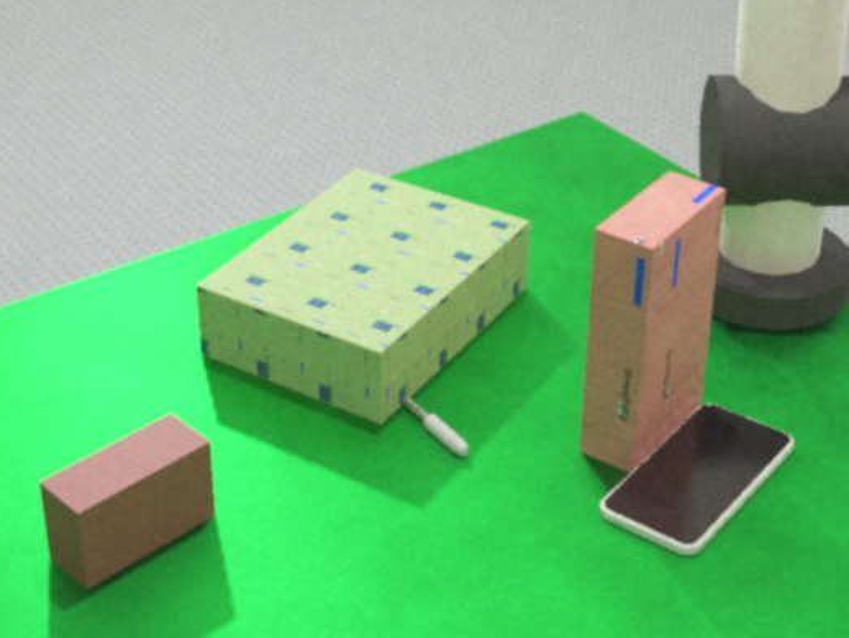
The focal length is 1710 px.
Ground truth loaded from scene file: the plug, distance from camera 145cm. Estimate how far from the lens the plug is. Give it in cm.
145 centimetres
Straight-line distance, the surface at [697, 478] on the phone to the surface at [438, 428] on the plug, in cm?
21.7 centimetres
